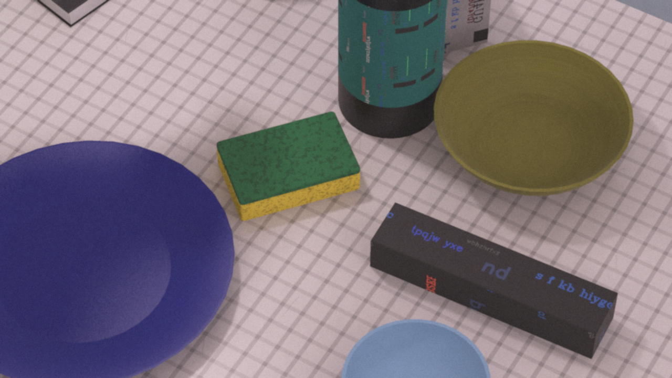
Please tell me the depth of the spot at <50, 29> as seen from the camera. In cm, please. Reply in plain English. 174 centimetres from the camera.
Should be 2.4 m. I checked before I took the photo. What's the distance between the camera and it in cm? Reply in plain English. Depth: 240 centimetres.
